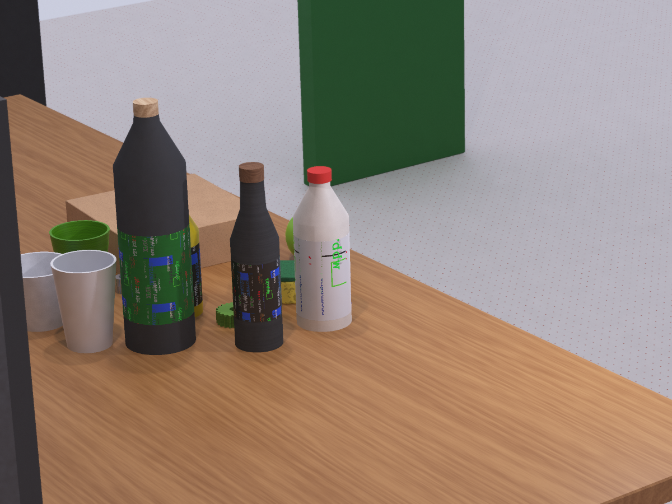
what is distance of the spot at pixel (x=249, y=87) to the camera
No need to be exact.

The spot at pixel (x=249, y=87) sits about 655 cm away.

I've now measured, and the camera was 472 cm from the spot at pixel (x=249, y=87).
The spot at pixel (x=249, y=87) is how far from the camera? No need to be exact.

472 cm.

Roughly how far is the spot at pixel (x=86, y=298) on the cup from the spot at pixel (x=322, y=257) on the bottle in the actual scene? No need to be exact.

I get 21 cm.

